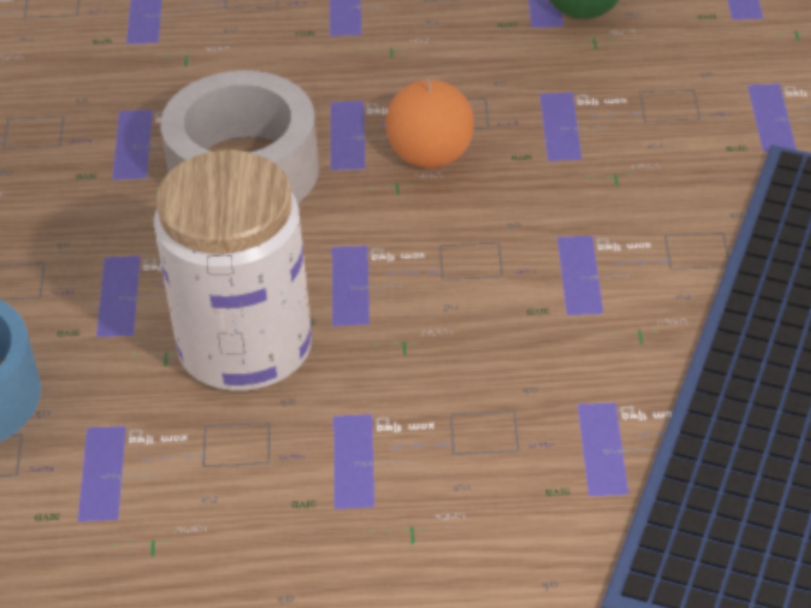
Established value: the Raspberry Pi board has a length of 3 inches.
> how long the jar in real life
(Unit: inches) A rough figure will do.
6 inches
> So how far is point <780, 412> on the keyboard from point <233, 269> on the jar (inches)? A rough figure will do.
14 inches
